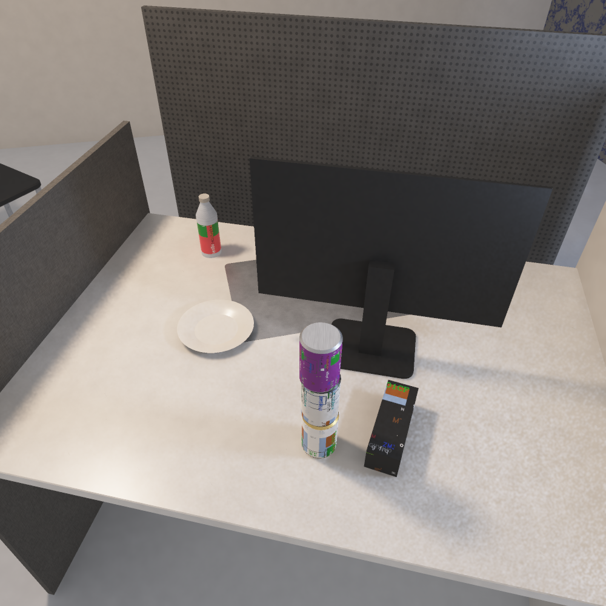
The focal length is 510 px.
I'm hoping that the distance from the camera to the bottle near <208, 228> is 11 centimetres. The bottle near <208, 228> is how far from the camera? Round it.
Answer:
Looks like 151 centimetres.
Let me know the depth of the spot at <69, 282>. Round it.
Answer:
Its depth is about 139 centimetres.
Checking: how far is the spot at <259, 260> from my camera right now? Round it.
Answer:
Depth: 118 centimetres.
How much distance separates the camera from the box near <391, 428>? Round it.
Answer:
Depth: 105 centimetres.
